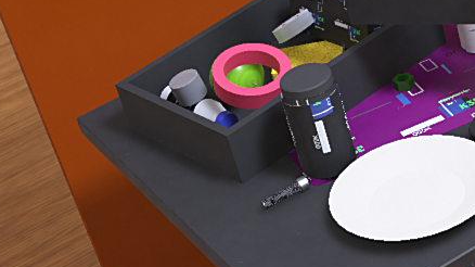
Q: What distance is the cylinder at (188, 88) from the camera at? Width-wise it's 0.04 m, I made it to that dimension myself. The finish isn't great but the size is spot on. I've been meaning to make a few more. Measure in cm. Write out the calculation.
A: Physical span = 4.0 cm (as stated)
Edge pixels: (174, 95), (200, 80)
Span in pixels = √((200 - 174)² + (95 - 80)²) = 30 px
Focal length ≈ 1380 px
Depth = focal length × physical span / span in pixels = 1380 × 4.0 / 30 = 184.0 cm
